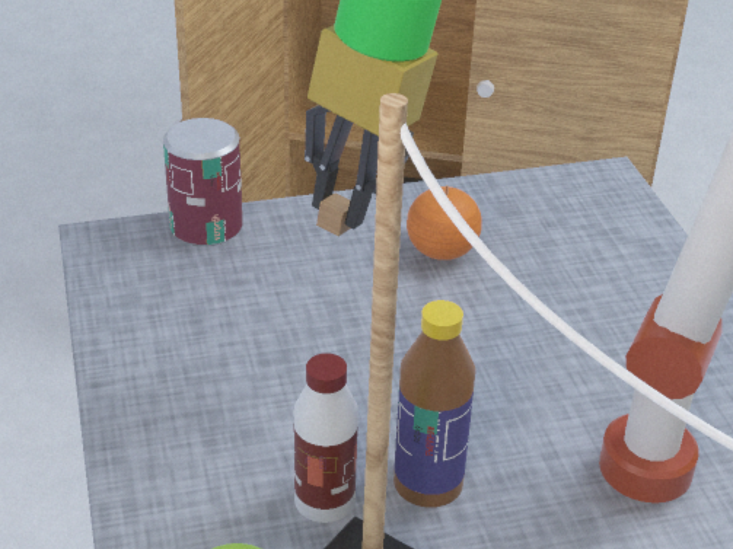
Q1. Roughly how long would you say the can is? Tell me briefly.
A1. Maybe 12.5 centimeters.

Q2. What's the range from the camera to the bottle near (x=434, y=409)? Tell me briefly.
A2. I'd estimate 93.8 centimeters.

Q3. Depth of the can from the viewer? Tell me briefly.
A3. Looks like 121.9 centimeters.

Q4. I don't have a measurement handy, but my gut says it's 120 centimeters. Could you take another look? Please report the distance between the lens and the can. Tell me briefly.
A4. I'd say 121.9 centimeters.

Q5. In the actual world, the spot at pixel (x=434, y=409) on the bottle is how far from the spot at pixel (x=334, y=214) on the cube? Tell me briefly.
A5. Straight line: 18.8 centimeters.

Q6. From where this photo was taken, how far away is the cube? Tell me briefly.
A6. The cube sits about 102.4 centimeters away.

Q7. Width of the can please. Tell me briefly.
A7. Looks like 7.2 centimeters.

